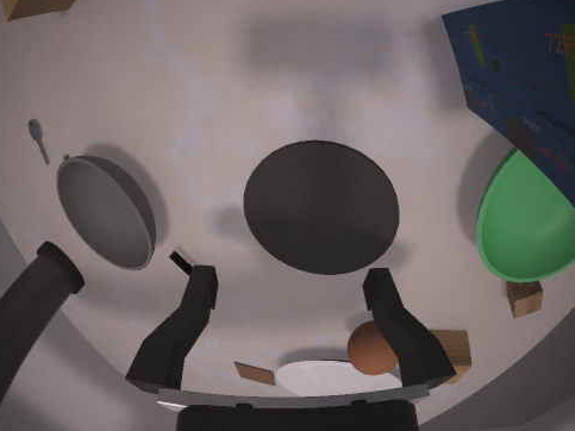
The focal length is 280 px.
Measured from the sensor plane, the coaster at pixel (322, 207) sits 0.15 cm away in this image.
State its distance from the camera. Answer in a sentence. It looks closer to 0.148 m, so I'd double-check that 0.15 cm.
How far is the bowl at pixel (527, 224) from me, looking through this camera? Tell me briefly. Roughly 0.118 m.
